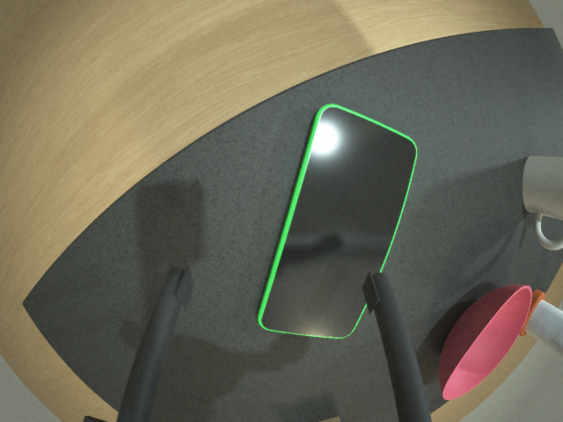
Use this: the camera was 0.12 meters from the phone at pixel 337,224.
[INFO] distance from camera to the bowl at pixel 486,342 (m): 0.156
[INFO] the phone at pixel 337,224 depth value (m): 0.12
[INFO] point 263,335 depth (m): 0.137
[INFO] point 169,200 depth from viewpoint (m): 0.117
